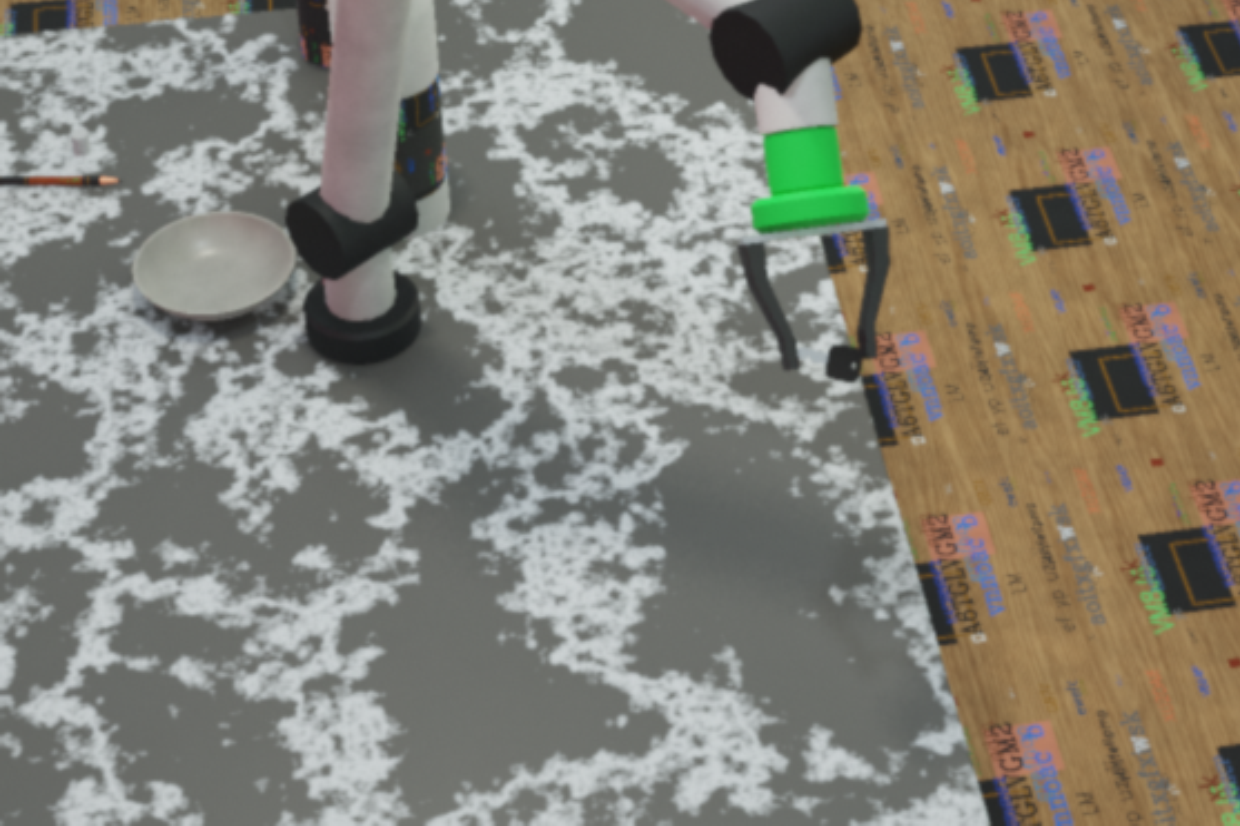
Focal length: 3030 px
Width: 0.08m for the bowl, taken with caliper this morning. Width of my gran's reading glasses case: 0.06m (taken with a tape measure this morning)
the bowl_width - 0.08m
